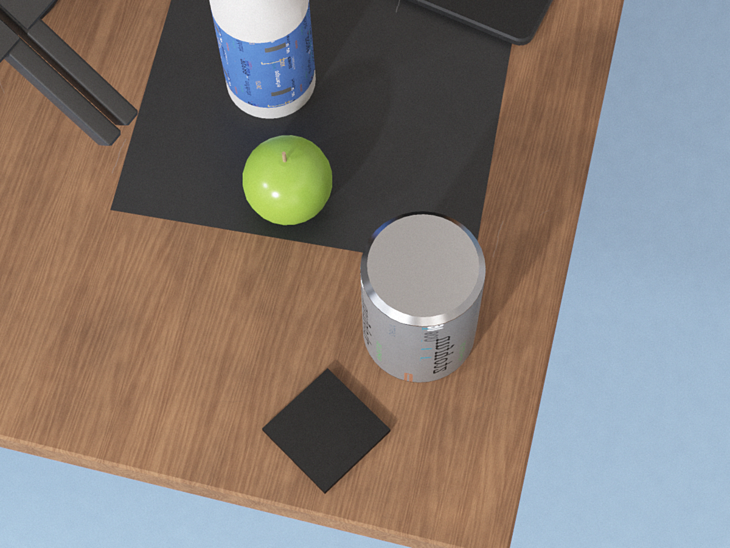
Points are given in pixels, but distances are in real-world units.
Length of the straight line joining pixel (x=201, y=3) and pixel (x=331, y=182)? 0.193 m.
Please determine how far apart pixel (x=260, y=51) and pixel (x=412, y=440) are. 0.27 m.
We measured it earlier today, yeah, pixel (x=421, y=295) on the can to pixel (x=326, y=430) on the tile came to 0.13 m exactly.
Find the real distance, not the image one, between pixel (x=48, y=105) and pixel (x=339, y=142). 0.21 m.
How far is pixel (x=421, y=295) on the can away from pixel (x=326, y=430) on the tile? 0.13 m.
